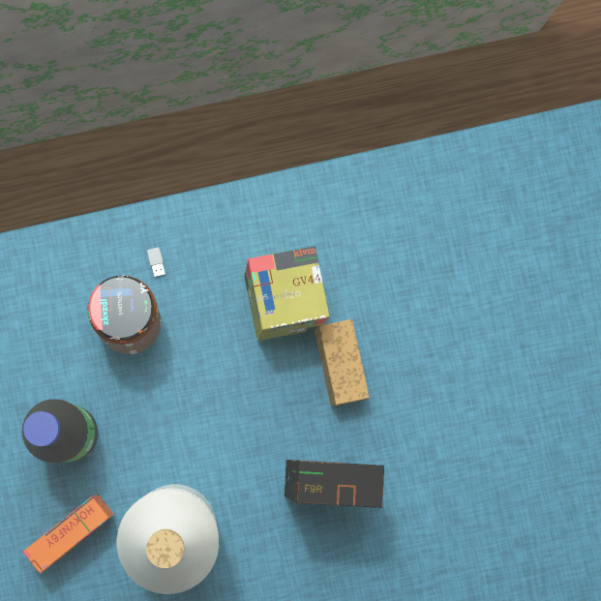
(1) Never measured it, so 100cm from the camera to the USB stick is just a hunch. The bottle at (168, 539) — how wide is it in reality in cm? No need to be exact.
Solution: 9
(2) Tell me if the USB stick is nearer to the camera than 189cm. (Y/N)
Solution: Y.
